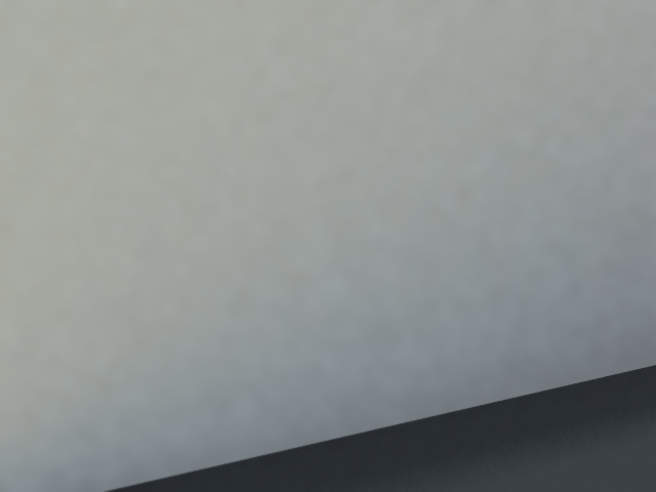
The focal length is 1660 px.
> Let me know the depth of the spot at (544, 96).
40.1 cm
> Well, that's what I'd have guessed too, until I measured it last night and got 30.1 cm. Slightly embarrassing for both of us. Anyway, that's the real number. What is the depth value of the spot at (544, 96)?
30.1 cm
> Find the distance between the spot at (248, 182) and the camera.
24.8 cm
